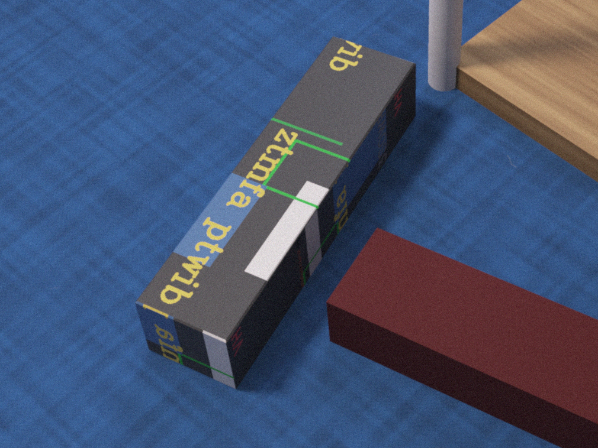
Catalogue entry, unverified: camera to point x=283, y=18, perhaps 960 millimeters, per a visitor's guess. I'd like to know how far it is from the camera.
682 millimeters

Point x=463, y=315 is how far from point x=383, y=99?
121 millimeters

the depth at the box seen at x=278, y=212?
551 millimeters

